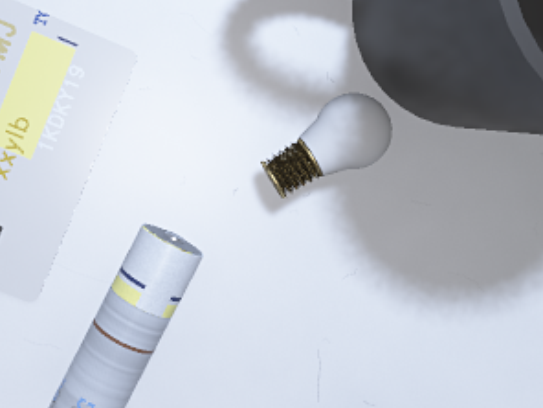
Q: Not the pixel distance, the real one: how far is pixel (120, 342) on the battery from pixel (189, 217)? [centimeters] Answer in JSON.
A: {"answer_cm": 4.5}
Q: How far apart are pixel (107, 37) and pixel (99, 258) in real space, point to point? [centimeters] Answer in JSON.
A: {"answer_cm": 6.9}
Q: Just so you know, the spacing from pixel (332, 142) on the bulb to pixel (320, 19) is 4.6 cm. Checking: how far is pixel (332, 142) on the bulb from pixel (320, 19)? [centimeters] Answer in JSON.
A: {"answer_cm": 4.6}
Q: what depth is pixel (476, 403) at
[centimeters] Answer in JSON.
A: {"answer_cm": 28.6}
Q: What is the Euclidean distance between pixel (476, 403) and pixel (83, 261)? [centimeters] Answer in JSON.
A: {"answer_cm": 14.6}
